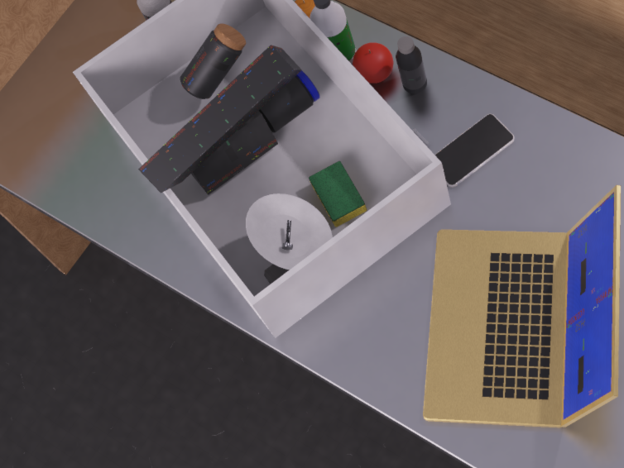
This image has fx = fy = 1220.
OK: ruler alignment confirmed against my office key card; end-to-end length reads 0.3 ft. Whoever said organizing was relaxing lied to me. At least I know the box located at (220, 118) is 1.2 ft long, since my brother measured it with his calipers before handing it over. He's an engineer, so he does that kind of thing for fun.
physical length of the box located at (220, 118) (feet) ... 1.2
